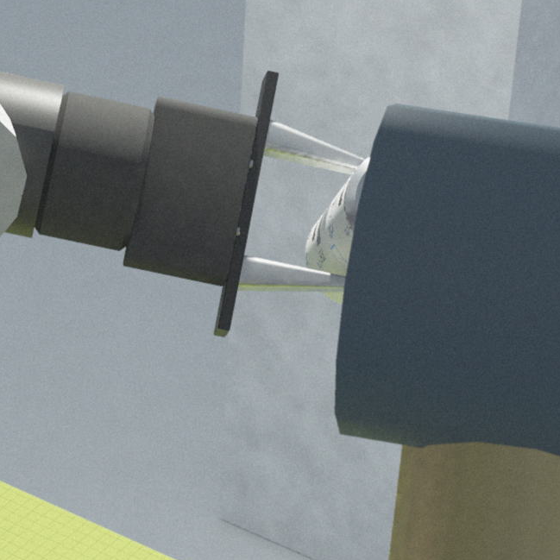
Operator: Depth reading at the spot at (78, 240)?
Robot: 1221 mm.
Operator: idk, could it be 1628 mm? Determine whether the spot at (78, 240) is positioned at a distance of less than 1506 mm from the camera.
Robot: Yes.
